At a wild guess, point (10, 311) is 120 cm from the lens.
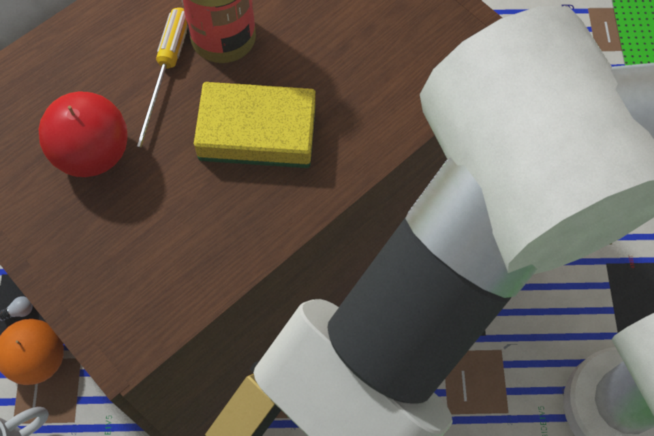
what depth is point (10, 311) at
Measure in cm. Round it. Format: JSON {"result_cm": 93}
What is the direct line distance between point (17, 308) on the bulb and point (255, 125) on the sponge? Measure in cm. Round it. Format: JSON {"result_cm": 44}
